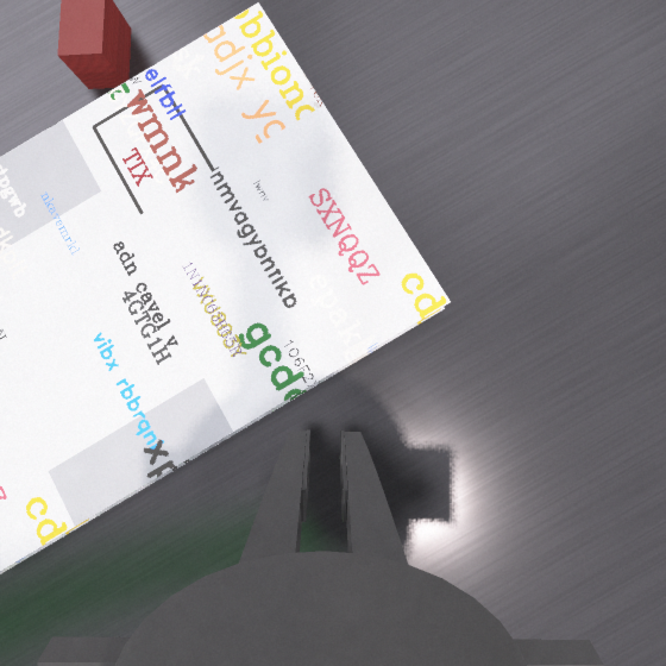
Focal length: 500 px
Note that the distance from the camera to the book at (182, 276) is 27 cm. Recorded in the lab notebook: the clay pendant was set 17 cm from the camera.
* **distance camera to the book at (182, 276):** 27 cm
